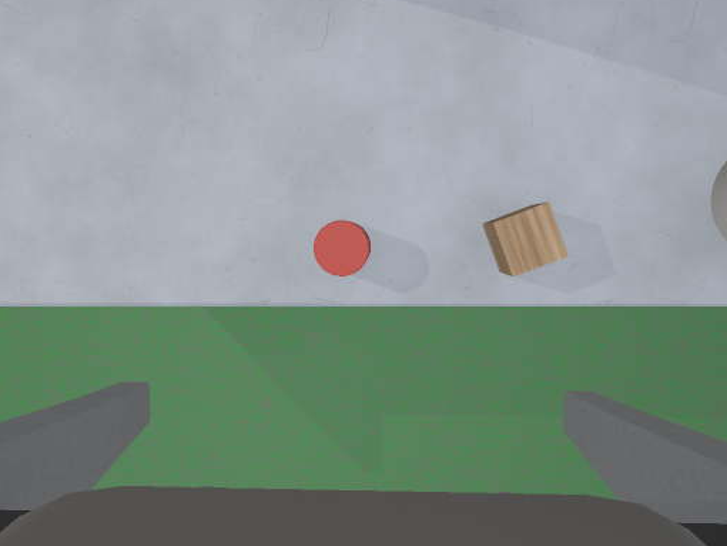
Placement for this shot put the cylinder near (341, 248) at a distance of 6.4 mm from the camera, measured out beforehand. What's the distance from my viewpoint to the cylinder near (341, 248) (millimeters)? 6.4 mm can't be right. It looks like about 230 mm.
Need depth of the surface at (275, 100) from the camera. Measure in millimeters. 251 mm, roughly.
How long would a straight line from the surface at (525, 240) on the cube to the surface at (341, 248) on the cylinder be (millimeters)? Close to 84 mm.
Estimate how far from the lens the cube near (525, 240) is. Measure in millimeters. It's 226 mm away.
